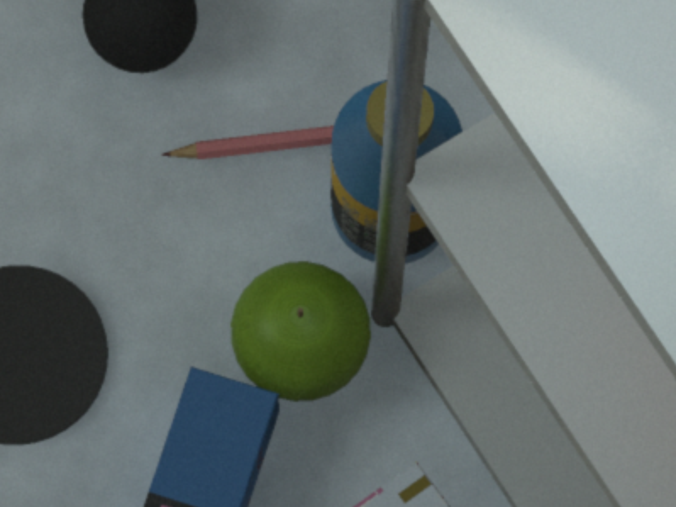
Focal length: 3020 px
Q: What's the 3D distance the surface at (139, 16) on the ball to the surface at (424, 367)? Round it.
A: The distance is about 22 centimeters.
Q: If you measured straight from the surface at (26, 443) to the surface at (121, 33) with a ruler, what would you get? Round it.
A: Estimated: 20 centimeters.
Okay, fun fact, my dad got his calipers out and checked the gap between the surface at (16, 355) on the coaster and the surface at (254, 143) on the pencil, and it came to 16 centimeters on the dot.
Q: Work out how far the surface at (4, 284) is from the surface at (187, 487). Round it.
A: 15 centimeters
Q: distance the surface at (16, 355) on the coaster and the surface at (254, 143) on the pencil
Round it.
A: I get 16 centimeters.
